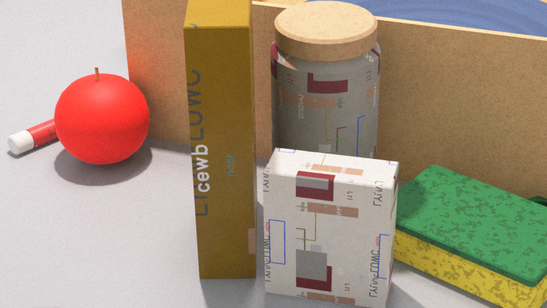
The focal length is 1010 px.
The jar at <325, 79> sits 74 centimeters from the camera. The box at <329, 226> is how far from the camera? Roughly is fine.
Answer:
70 centimeters
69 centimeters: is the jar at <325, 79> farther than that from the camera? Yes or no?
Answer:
yes
